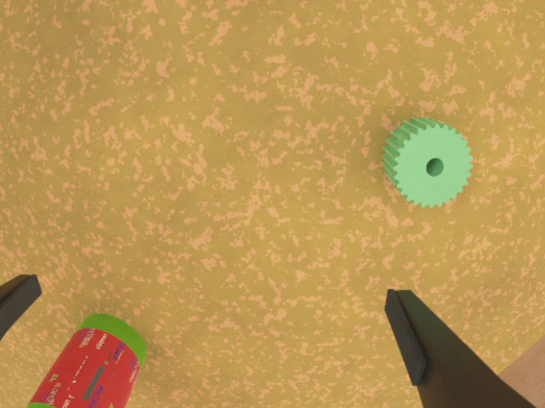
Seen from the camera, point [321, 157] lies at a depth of 17 cm.
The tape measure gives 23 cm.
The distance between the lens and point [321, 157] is 23 cm.
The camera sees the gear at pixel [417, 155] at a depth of 20 cm.
